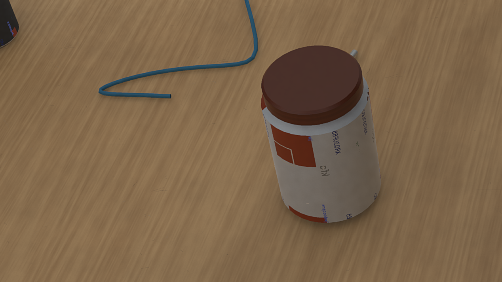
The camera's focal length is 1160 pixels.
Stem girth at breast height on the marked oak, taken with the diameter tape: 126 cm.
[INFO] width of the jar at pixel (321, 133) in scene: 7.9 cm
